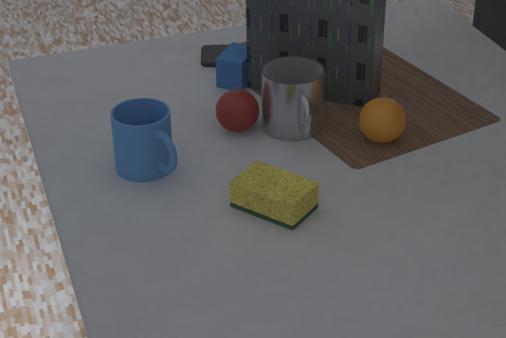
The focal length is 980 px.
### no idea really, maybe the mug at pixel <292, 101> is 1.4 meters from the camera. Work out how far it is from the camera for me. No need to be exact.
about 1.3 meters

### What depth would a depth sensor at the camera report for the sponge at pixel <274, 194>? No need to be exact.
about 1.2 meters

